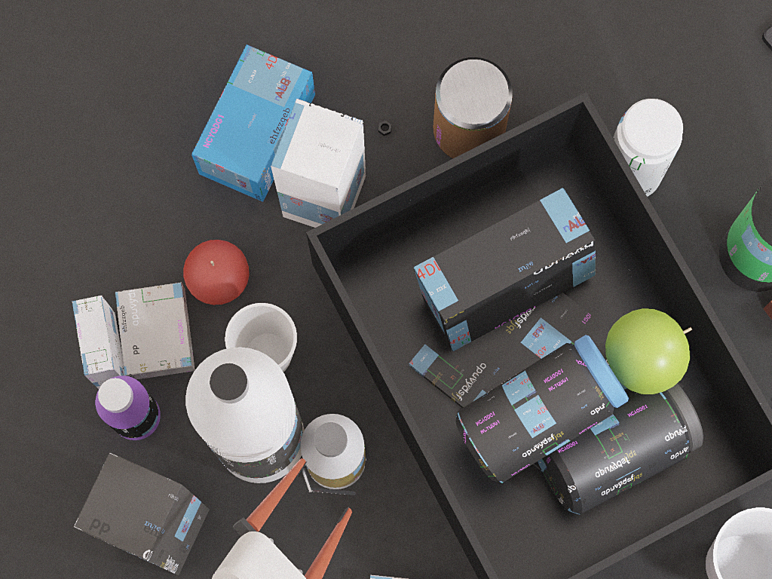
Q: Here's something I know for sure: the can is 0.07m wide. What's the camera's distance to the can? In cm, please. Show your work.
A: Real size = 7.0 cm (given)
Opposite edges: (435, 105), (509, 110)
Size in the image = sqrt((509 - 435)**2 + (110 - 105)**2) = 74 px
Focal length ~ 1600 px
Distance = focal length * real size / size in the image = 1600 * 7.0 / 74 = 151.4 cm
